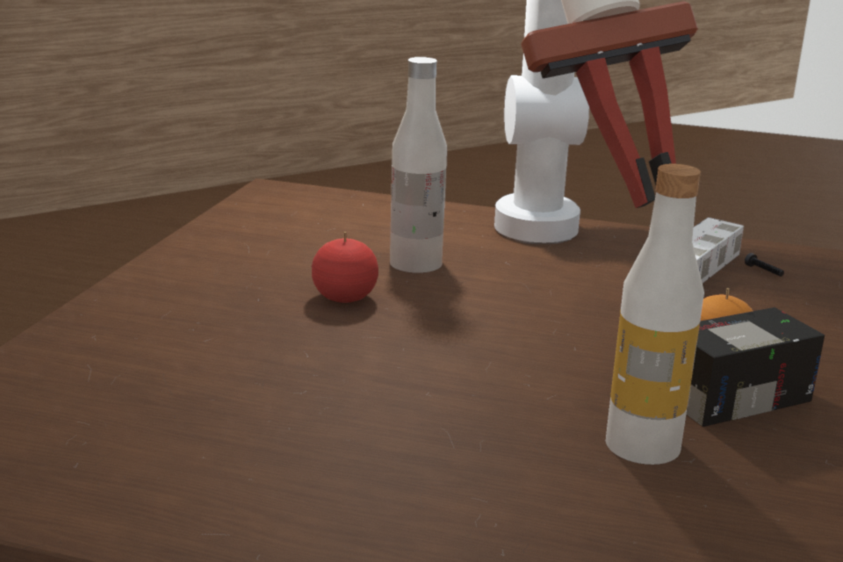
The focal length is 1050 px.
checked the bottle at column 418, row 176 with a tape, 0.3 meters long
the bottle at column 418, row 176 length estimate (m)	0.3
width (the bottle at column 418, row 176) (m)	0.07
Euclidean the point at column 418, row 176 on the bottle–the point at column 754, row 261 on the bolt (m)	0.52
